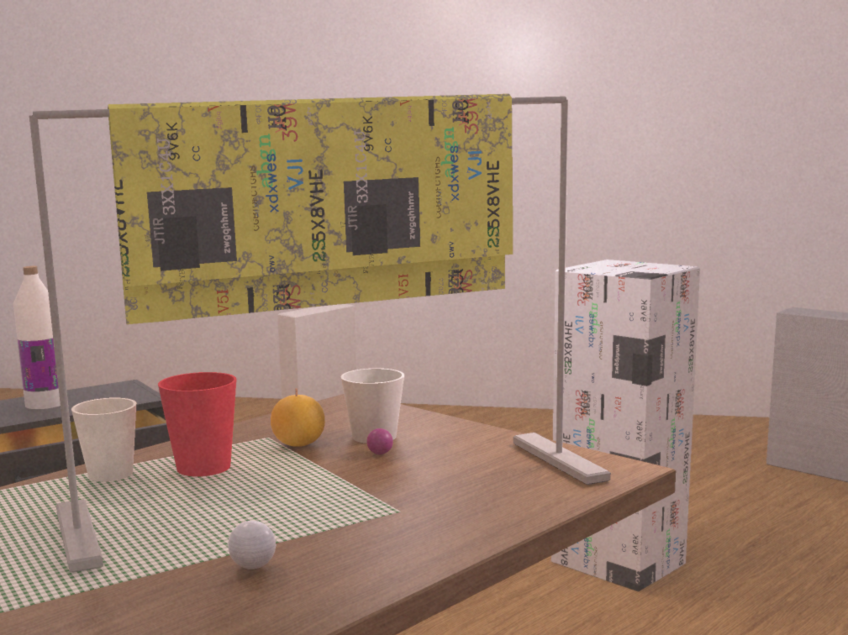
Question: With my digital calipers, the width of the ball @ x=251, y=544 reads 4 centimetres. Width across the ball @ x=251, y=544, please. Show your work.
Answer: Real size ≈ 4.0 cm (as stated)
Answer: 4.0 cm
